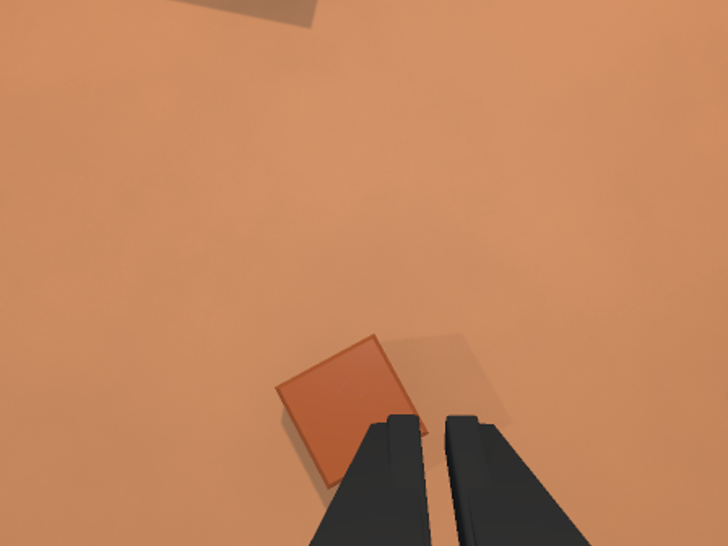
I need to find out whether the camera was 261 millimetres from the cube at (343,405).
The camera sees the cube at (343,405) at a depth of 193 millimetres.
